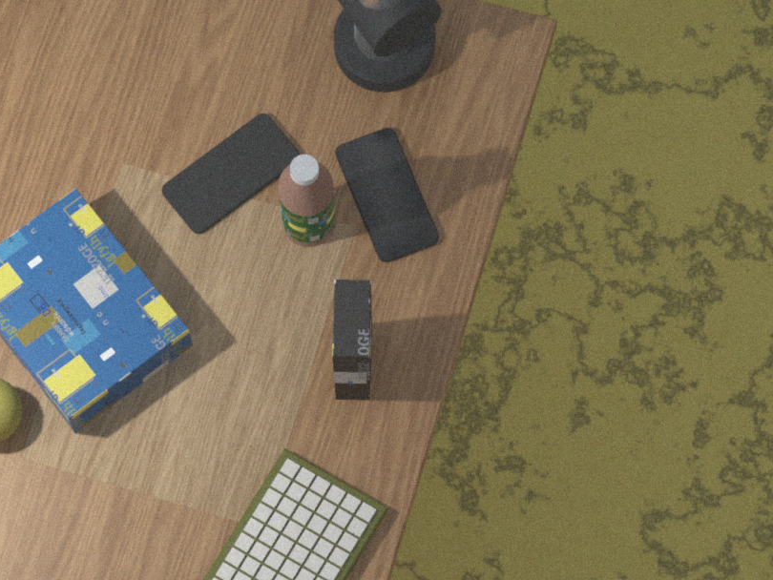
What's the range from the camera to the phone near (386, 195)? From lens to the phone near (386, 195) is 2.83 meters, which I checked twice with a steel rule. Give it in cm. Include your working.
Distance from the camera: about 283.0 cm (your figure)
So the depth is 283.0 cm.
